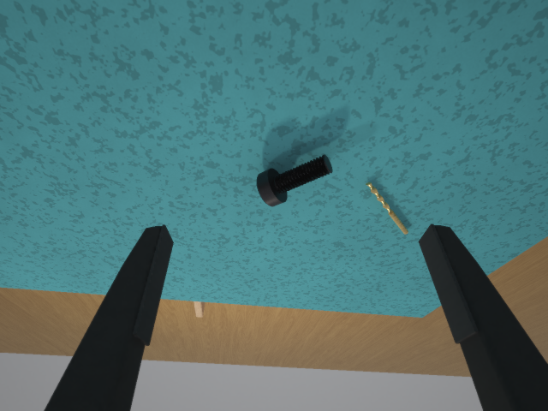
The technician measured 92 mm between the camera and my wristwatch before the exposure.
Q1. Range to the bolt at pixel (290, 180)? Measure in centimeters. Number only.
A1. 14.9

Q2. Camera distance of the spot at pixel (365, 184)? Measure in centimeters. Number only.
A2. 16.8

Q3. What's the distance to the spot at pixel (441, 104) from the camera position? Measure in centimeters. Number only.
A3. 12.9

